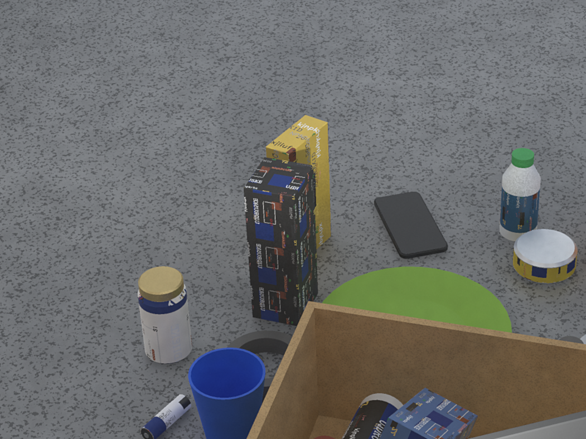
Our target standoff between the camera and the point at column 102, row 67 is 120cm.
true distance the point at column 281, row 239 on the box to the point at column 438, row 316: 24cm
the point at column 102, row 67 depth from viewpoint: 247cm
